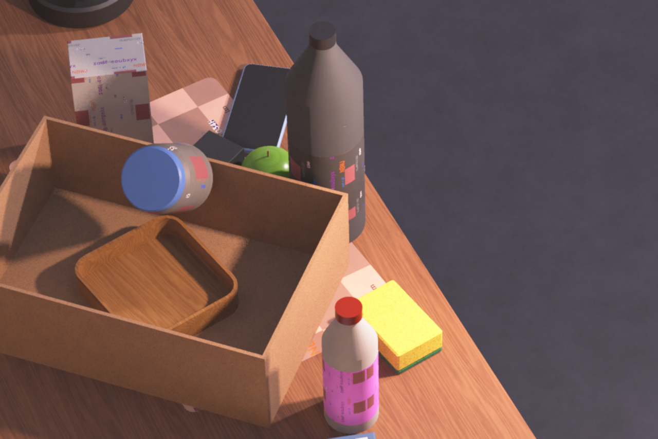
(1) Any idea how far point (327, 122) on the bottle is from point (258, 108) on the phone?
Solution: 1 ft
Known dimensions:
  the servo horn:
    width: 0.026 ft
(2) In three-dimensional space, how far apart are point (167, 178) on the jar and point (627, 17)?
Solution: 5.7 ft
